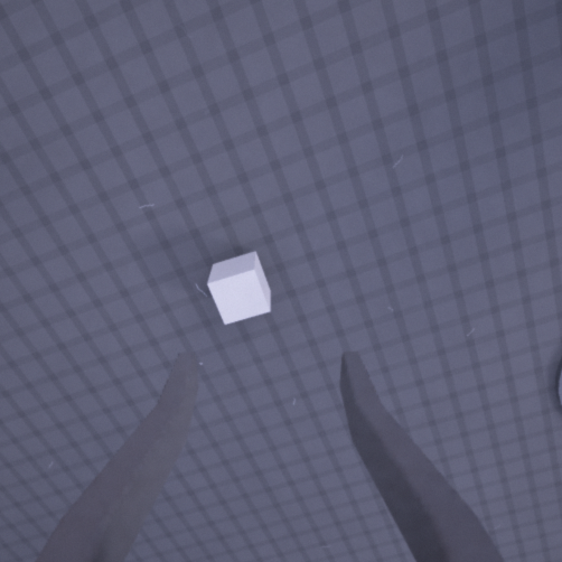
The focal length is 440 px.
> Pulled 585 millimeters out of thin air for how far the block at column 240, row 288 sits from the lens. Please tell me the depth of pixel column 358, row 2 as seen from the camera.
Approx. 189 millimeters.
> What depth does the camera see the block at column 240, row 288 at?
Approx. 218 millimeters.
